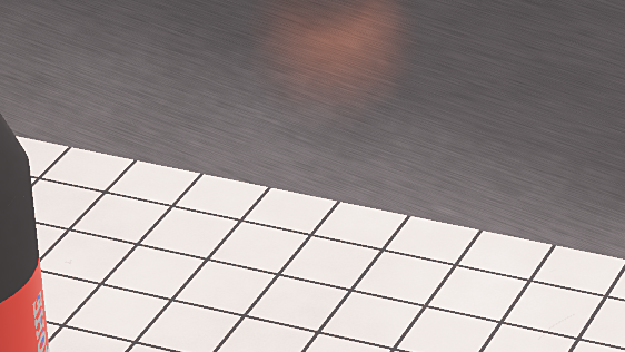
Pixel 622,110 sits 5 feet from the camera.
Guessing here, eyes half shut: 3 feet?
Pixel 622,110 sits 5 feet from the camera.
